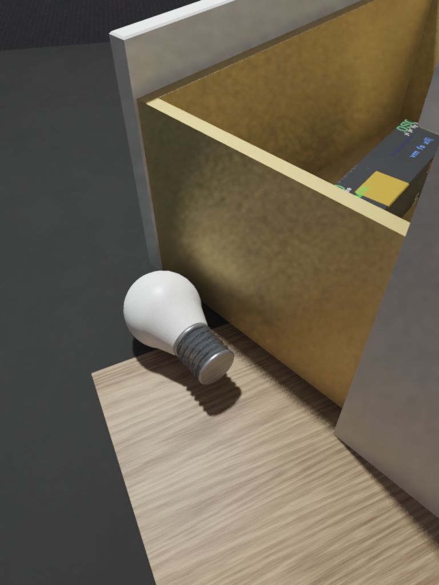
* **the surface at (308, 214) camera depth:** 20.1 centimetres
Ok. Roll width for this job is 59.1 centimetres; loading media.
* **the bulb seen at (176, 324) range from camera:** 27 centimetres
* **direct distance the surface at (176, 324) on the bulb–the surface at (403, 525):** 15.5 centimetres
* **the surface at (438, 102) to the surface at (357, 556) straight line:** 20 centimetres
